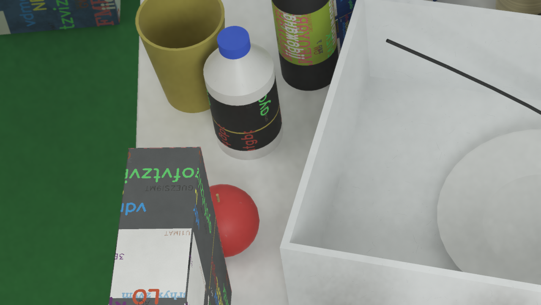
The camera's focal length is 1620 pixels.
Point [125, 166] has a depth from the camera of 2.7m.
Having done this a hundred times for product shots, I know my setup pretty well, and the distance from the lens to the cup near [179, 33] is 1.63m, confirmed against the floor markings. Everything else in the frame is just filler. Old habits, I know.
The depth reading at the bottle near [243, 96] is 1.51m.
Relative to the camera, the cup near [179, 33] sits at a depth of 1.63m.
